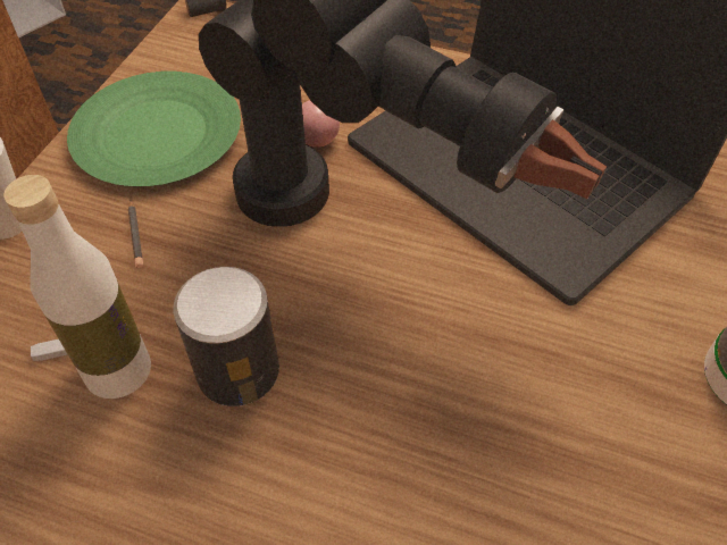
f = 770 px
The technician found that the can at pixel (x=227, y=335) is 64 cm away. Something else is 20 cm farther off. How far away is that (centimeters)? 84 cm
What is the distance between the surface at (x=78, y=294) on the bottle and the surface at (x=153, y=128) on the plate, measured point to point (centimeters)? 40.5 cm
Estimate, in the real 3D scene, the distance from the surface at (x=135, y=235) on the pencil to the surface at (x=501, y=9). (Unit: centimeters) 52.7 cm
